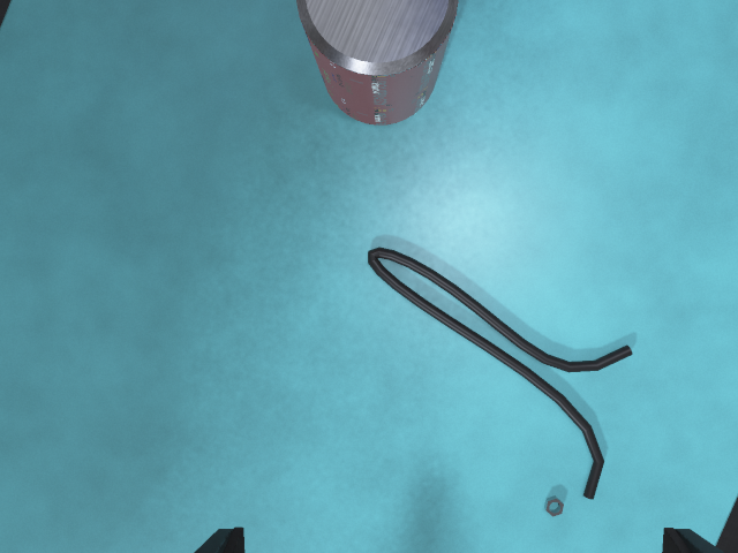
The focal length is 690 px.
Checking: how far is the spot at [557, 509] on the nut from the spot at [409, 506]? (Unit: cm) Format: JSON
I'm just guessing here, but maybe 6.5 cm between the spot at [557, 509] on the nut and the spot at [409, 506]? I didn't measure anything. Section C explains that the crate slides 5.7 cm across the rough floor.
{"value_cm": 8.7}
